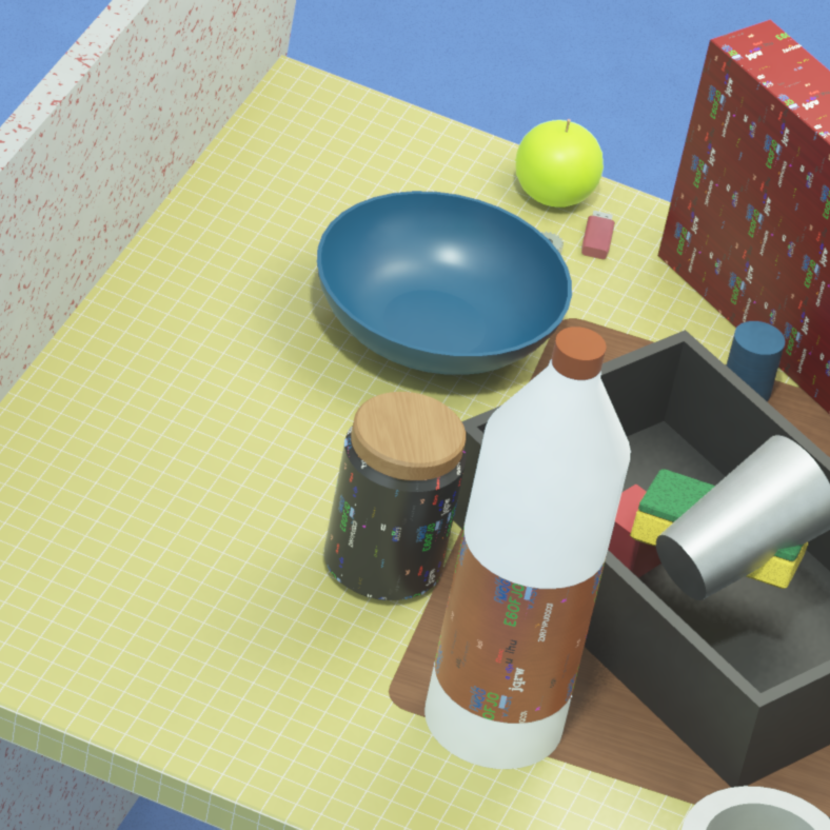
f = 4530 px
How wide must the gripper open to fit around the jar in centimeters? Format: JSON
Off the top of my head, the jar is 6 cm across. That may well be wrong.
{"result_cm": 8}

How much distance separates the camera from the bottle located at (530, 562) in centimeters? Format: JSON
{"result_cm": 271}

